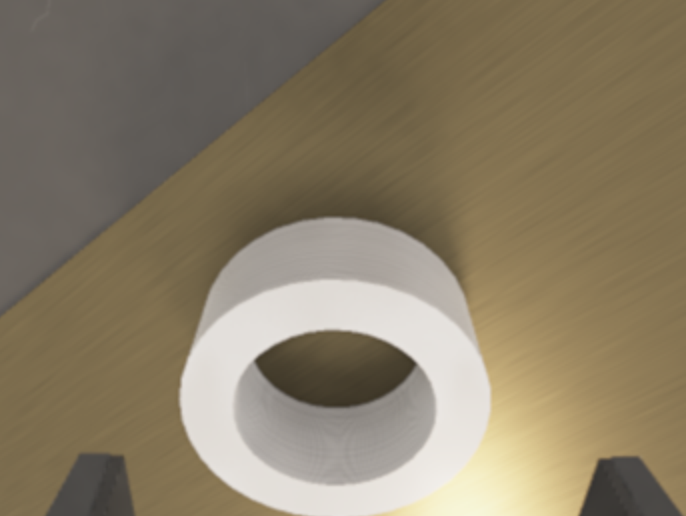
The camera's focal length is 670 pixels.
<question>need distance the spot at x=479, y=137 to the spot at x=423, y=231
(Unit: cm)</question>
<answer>4 centimetres</answer>
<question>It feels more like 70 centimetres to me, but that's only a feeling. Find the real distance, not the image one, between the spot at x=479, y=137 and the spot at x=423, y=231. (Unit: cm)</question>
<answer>4 centimetres</answer>
